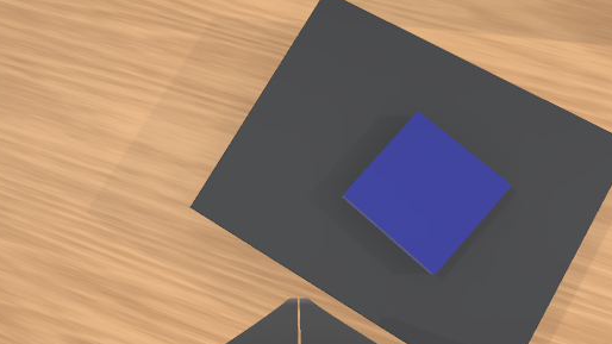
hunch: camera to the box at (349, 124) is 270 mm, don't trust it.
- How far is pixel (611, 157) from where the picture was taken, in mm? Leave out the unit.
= 197
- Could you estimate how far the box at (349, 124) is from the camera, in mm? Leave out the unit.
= 205
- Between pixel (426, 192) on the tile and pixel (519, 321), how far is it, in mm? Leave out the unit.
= 82
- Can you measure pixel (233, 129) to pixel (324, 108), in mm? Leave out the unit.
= 73
